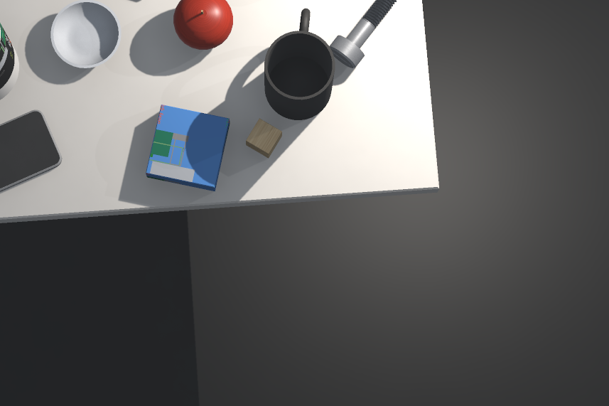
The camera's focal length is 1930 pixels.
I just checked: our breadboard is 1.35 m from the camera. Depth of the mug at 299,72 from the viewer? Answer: 2.17 m
